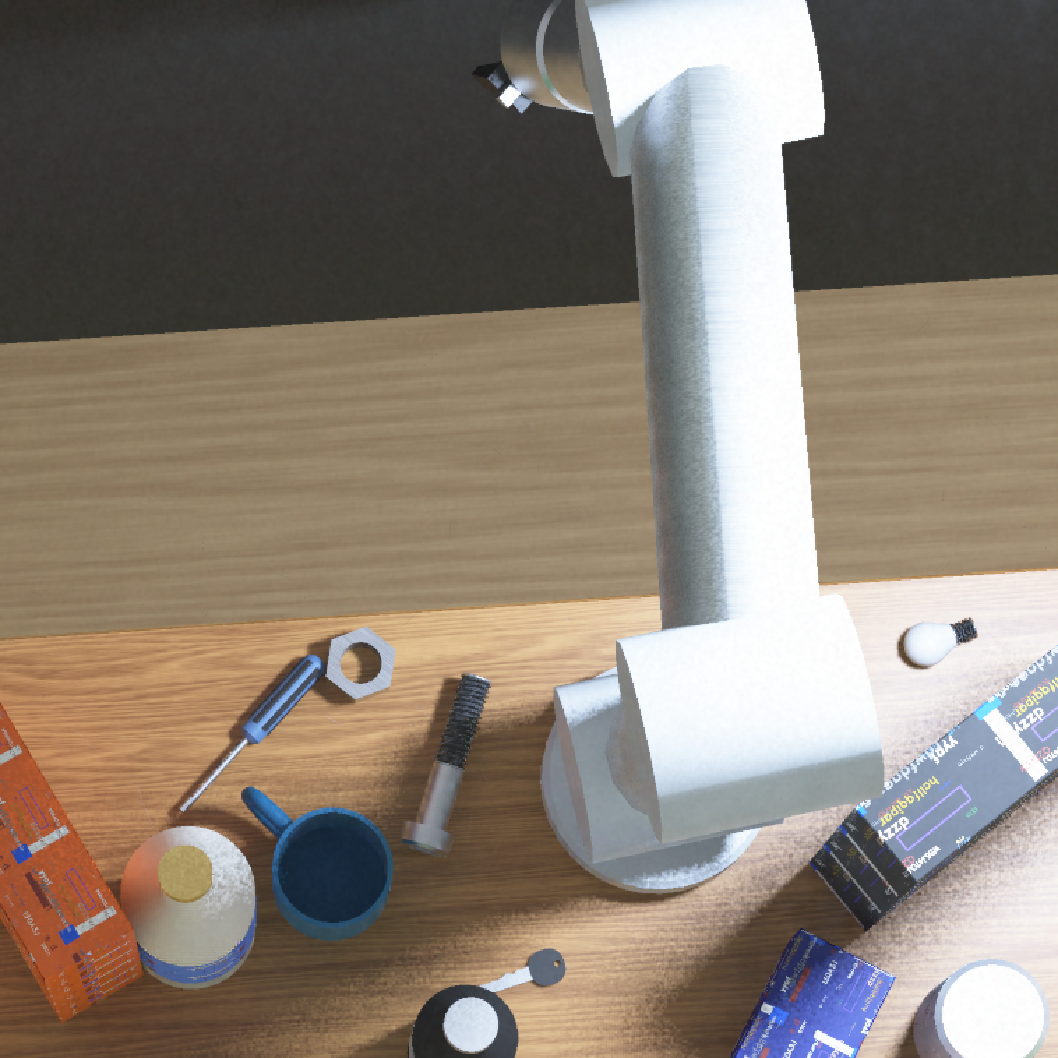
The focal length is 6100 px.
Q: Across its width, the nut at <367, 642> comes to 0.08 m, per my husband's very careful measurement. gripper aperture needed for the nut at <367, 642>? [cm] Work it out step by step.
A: Real span = 8.0 cm (given)
There's nothing to calculate: the width is 8.0 cm.
